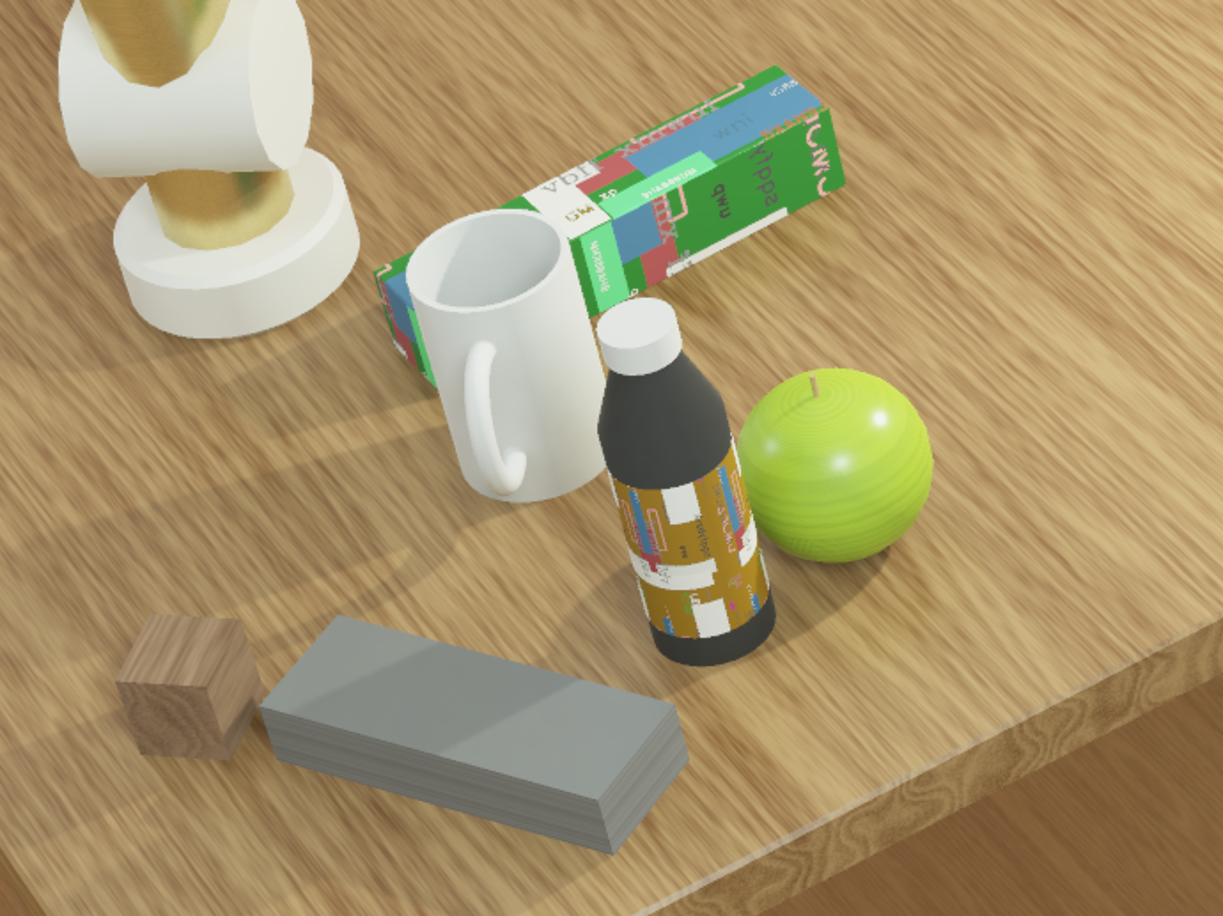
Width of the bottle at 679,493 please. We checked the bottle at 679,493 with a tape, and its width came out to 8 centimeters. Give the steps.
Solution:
True size = 8.0 cm (given)
Answer: 8.0 cm
